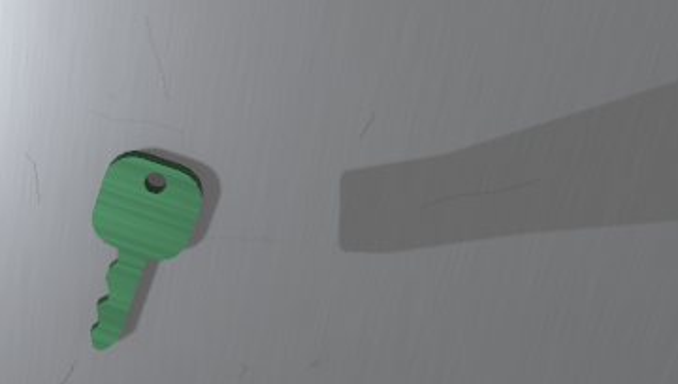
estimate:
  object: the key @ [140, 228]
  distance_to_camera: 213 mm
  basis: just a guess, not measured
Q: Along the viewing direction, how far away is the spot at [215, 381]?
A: The spot at [215, 381] is at a depth of 187 mm.
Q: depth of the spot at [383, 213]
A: The depth of the spot at [383, 213] is 177 mm.
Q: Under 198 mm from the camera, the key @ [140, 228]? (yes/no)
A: Yes.
